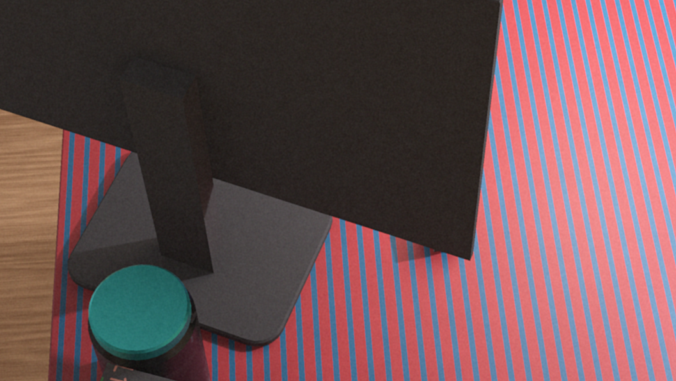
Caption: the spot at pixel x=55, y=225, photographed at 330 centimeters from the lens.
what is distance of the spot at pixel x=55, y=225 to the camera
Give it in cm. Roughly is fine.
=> 330 centimeters
